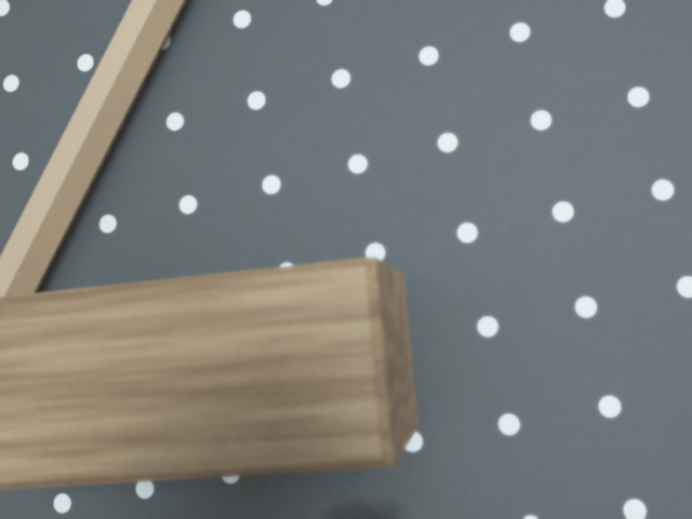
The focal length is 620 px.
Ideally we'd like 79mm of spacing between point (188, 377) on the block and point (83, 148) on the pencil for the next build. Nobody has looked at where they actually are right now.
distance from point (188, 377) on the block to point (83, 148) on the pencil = 64mm
